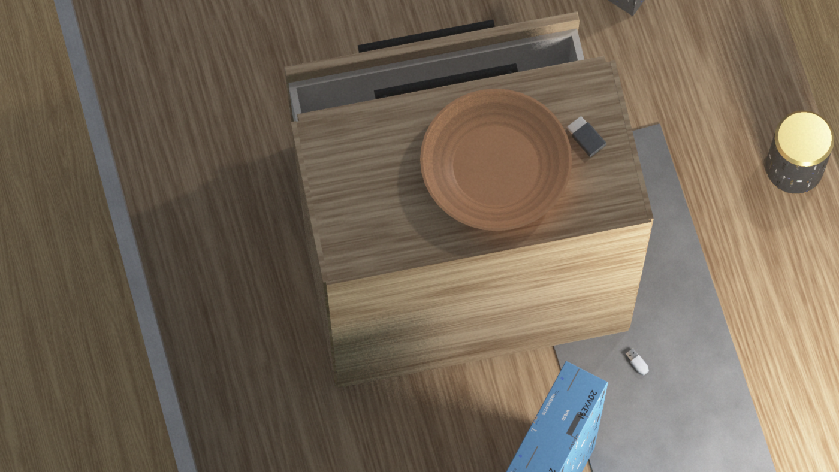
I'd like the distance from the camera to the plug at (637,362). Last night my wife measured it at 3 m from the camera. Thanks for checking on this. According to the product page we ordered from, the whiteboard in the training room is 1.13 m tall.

3 m

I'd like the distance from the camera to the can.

2.99 m

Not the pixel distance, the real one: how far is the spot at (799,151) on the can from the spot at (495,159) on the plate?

0.42 m

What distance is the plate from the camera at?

2.71 m

